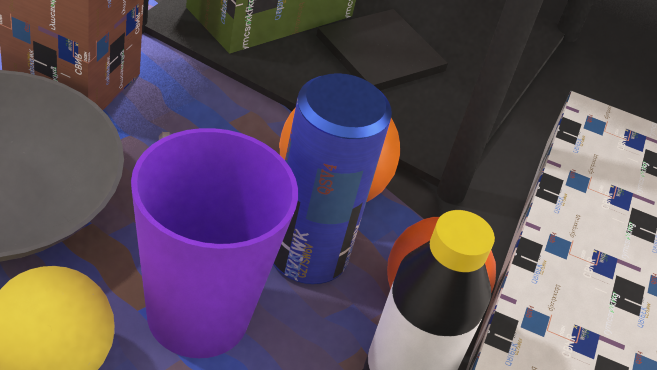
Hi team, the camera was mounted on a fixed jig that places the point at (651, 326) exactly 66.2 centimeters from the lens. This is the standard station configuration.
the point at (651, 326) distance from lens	66.2 centimeters
